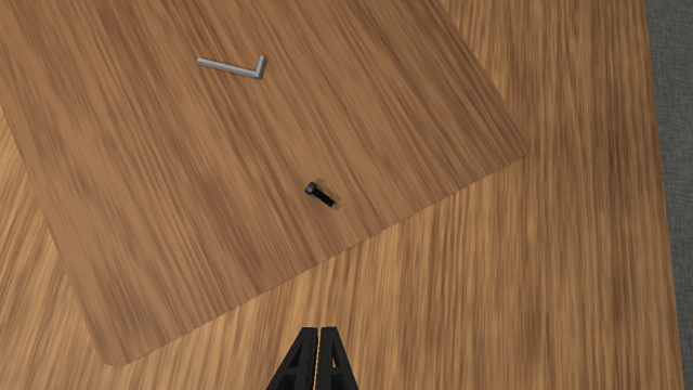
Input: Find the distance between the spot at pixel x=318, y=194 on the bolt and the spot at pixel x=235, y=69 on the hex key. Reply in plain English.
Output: It's about 15 centimetres.
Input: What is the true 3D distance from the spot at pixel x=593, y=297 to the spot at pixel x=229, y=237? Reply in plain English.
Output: 35.3 centimetres
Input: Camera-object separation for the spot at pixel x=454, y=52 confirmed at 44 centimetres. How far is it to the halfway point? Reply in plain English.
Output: It works out to 22 centimetres.
